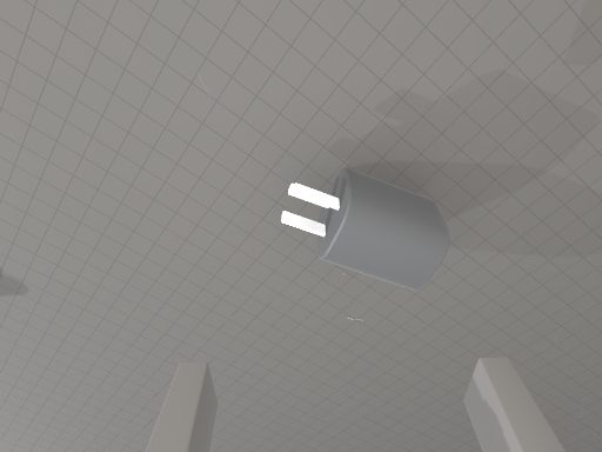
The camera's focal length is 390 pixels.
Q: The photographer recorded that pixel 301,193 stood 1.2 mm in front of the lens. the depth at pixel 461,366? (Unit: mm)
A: 227 mm.
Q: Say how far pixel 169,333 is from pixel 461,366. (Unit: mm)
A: 169 mm.
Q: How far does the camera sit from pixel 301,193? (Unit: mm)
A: I think there's been a mix-up: it looks like 137 mm, not 1.2 mm.
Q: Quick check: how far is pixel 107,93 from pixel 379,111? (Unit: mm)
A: 103 mm.
